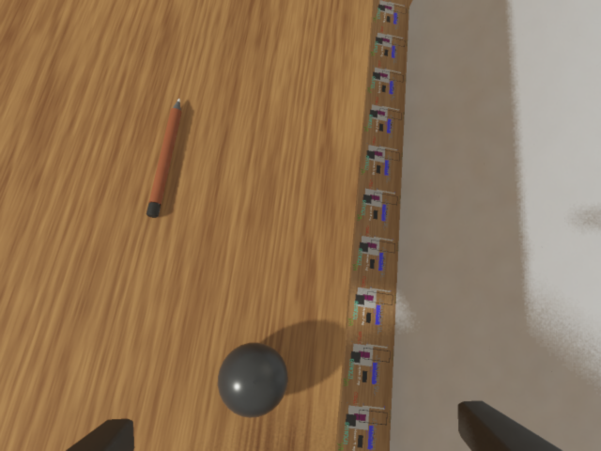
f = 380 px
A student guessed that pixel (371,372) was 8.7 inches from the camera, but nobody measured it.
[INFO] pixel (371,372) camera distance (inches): 40.2
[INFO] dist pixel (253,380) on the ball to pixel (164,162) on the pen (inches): 6.5
